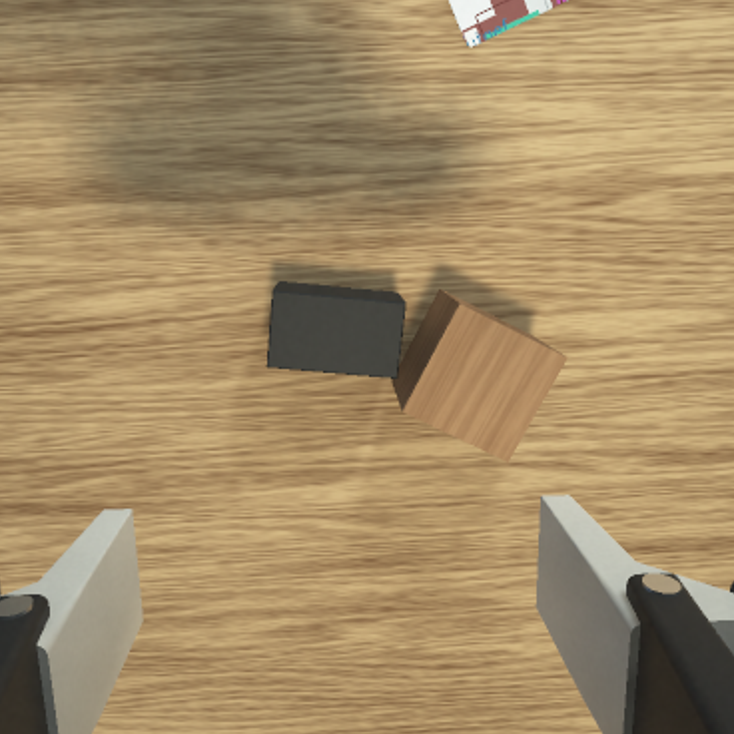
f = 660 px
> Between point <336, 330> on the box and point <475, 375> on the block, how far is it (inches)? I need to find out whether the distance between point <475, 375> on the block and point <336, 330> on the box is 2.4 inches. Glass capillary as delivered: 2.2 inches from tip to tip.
2.6 inches
